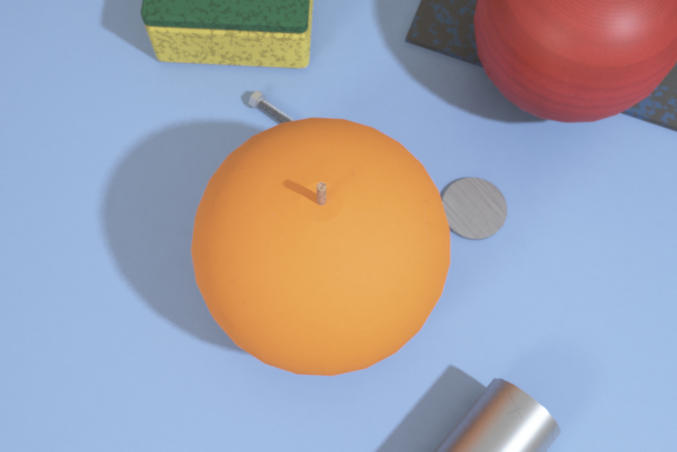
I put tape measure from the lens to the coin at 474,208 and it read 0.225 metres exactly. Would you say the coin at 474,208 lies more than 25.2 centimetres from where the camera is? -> no
